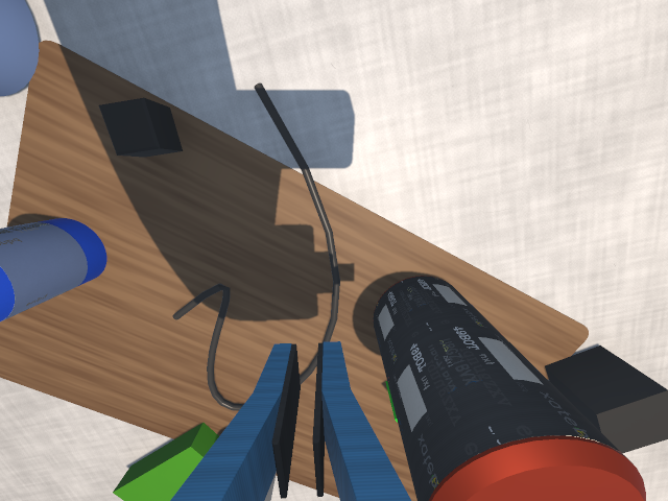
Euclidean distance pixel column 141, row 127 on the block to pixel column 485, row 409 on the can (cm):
19.2
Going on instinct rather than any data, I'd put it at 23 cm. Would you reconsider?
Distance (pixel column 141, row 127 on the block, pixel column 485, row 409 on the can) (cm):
19.2
